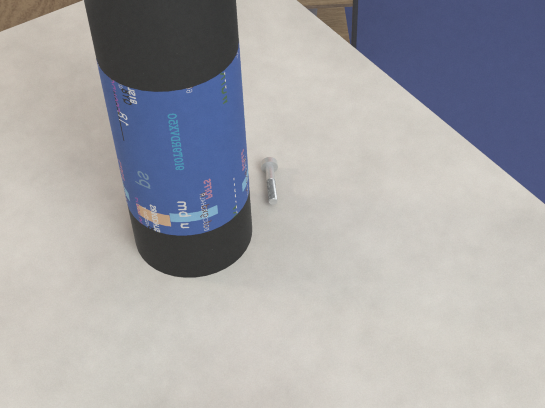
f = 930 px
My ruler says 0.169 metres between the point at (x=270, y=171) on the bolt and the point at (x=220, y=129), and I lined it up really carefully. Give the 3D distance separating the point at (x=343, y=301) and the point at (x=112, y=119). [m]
0.229
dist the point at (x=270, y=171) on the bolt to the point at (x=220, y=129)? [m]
0.169
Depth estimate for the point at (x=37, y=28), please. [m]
0.993
